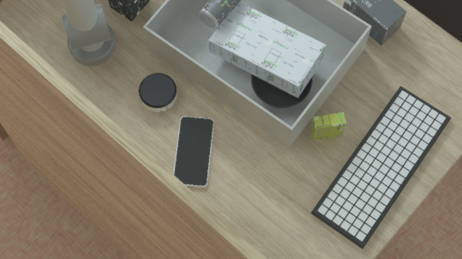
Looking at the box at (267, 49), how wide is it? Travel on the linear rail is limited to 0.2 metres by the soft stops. 0.13 metres
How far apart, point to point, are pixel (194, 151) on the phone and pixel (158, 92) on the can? 0.15 metres
